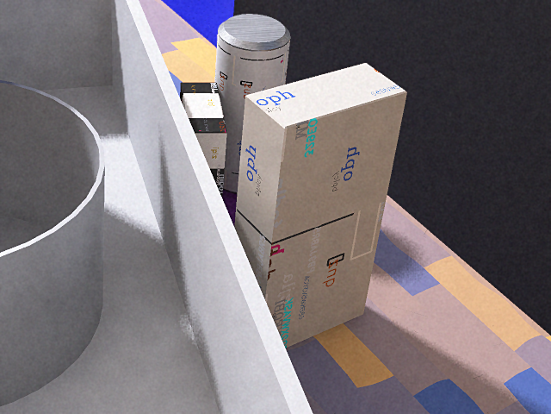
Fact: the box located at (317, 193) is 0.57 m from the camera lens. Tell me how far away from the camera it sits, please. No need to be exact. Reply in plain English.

Seen from the camera, the box located at (317, 193) lies at a depth of 0.57 m.

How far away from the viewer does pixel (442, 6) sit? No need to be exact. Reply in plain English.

The distance between the lens and pixel (442, 6) is 1.07 m.

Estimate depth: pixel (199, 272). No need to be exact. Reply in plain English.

Along the camera's viewing axis, pixel (199, 272) is 0.6 m out.

